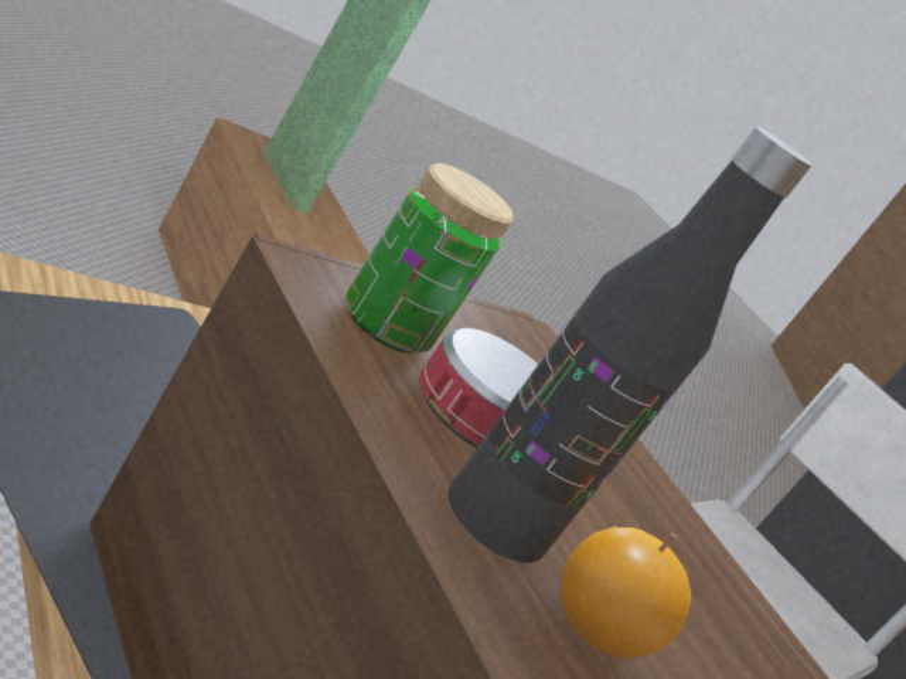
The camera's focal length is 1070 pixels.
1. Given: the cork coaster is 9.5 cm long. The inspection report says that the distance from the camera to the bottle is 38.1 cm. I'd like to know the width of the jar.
About 4.8 cm.
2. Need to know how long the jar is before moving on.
About 8.9 cm.
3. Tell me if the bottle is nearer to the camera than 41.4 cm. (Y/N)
Y.
